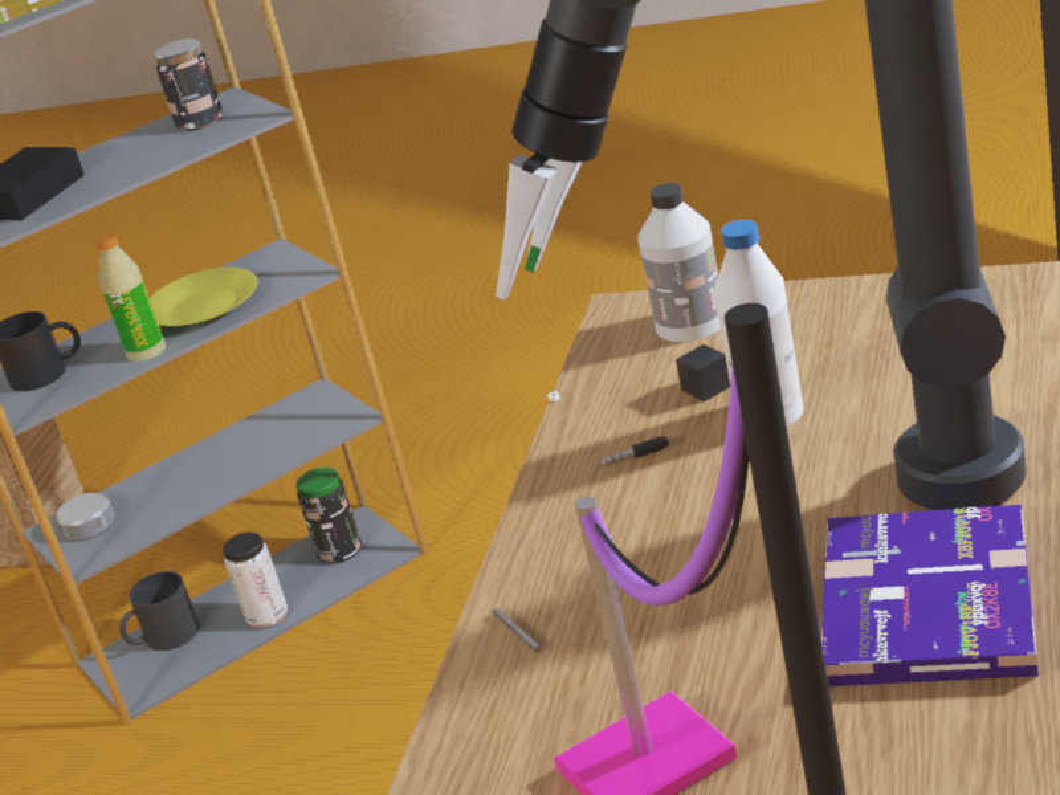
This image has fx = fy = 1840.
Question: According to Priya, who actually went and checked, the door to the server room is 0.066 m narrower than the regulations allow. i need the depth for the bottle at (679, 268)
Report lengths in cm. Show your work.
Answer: Actual size ≈ 6.6 cm
Endpoints: (644, 268), (713, 255)
Size in pixels = √((713 − 644)² + (268 − 255)²) = 70 px
Depth = focal length × actual size ÷ size in pixels = 1840 × 6.6 ÷ 70 = 173.5 cm
